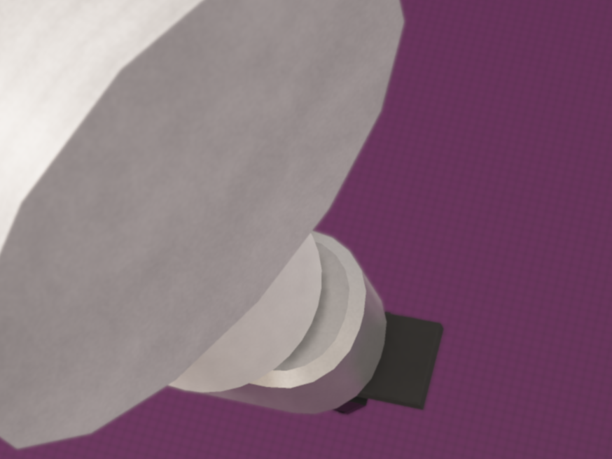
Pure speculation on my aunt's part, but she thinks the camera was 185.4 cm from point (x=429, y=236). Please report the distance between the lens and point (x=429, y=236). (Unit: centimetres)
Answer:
about 164.8 cm
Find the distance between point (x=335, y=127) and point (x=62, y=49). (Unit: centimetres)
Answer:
about 7.8 cm
